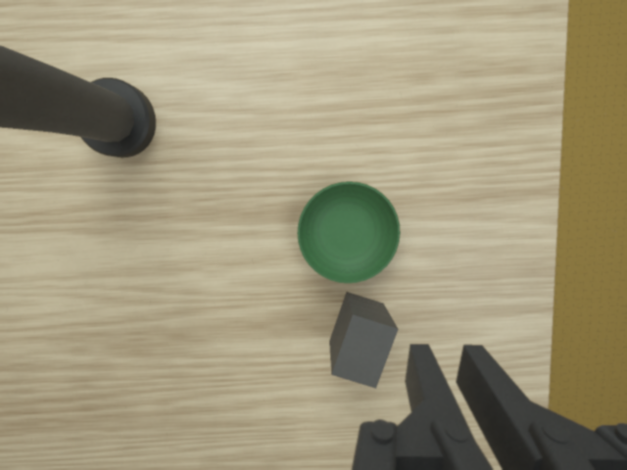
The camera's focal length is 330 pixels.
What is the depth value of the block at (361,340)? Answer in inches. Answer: 13.8 inches
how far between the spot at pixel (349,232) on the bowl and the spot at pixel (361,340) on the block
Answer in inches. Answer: 5.2 inches
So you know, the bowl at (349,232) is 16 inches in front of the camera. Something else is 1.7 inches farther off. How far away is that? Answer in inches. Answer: 17.7 inches
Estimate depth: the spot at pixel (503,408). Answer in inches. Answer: 2.9 inches
